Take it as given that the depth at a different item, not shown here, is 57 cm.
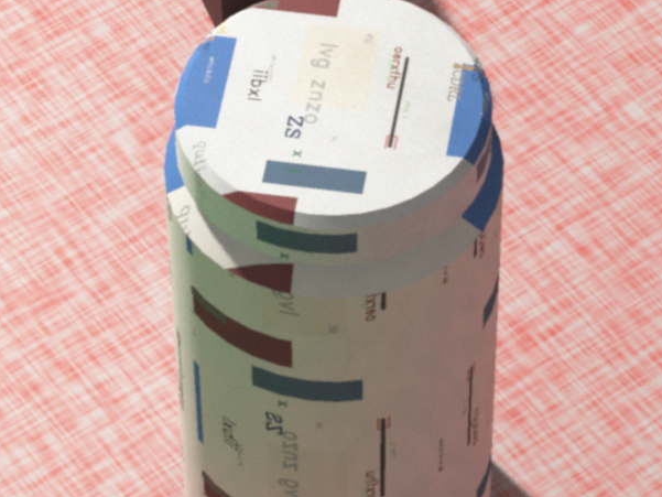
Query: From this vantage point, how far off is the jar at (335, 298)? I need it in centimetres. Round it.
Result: 75 cm
